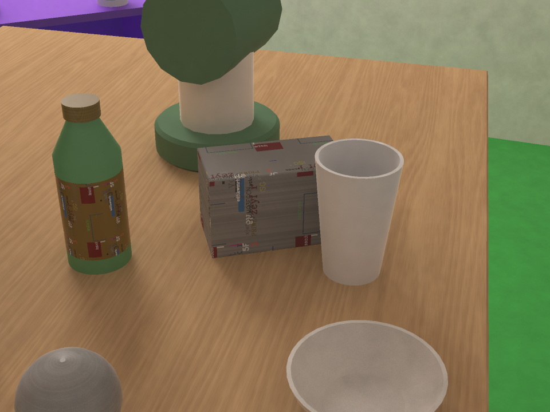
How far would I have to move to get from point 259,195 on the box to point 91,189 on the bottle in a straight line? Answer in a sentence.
Point 259,195 on the box and point 91,189 on the bottle are 14.3 centimeters apart.
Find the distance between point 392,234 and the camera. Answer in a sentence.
The z-distance from the camera to point 392,234 is 73.7 centimeters.
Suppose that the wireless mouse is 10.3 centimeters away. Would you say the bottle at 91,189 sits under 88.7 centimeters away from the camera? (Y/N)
Y
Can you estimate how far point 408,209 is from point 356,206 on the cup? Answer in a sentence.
From point 356,206 on the cup to point 408,209 it is 17.6 centimeters.
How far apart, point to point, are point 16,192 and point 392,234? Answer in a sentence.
As the crow flies, point 16,192 to point 392,234 is 38.5 centimeters.
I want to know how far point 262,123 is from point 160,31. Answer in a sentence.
Between point 262,123 and point 160,31, the distance is 15.6 centimeters.
